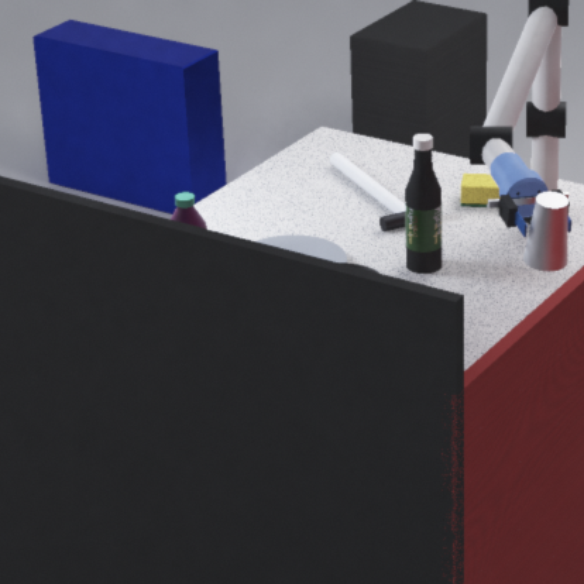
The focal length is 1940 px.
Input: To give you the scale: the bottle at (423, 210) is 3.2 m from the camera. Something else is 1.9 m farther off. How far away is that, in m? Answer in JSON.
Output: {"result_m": 5.1}
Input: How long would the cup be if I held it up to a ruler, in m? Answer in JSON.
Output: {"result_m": 0.1}
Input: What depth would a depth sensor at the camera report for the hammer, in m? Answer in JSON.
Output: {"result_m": 3.5}
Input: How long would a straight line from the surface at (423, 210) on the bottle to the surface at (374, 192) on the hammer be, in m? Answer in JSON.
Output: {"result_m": 0.3}
